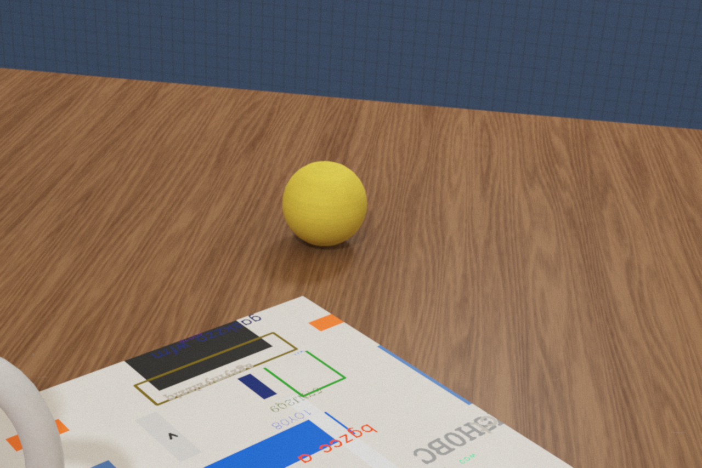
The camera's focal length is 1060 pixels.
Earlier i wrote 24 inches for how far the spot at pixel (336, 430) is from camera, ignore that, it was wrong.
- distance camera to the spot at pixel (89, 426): 14.4 inches
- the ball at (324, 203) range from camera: 20.3 inches
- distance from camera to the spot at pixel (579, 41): 106.1 inches
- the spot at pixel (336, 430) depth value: 14.6 inches
